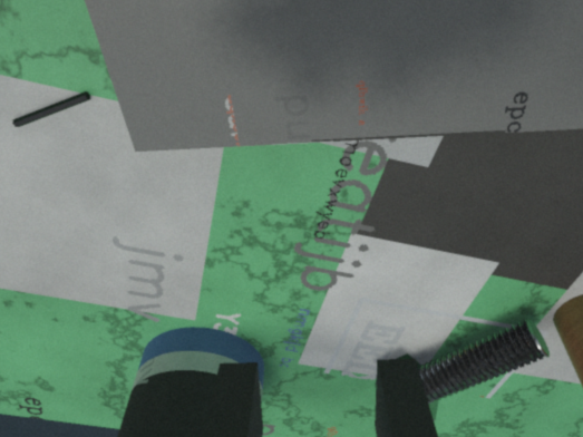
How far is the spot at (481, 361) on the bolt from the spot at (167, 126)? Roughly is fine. 0.18m
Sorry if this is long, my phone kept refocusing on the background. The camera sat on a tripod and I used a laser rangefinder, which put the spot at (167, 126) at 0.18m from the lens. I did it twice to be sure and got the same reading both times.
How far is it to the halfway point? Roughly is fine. 0.09m
